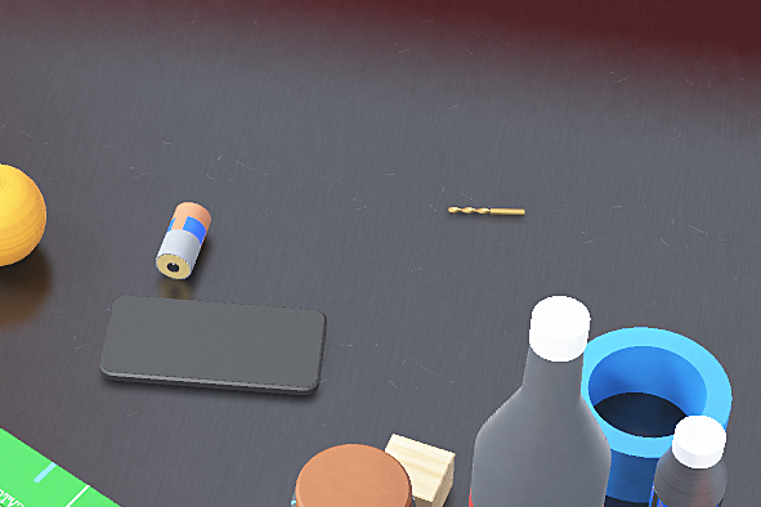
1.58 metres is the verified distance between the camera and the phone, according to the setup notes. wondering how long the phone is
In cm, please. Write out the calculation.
Depth: about 158.0 cm (from the question)
Endpoints: (104, 336), (322, 353)
Size in pixels = sqrt((322 - 104)^2 + (353 - 336)^2) = 219 px
Focal length: about 2340 px
Real size = depth * size in pixels / focal length = 158.0 * 219 / 2340 = 14.8 cm
